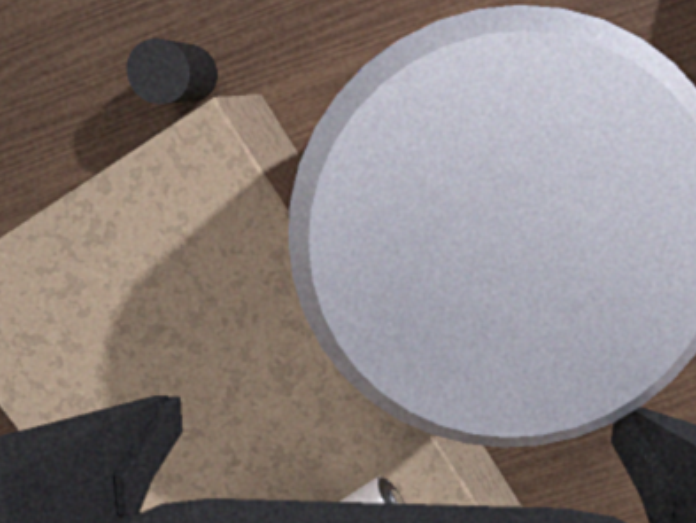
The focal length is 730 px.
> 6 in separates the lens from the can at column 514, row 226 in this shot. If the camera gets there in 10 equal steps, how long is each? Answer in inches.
0.6 in
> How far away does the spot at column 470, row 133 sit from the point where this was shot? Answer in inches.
5.9 in
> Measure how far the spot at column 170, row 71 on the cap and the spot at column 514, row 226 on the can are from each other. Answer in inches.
6.2 in
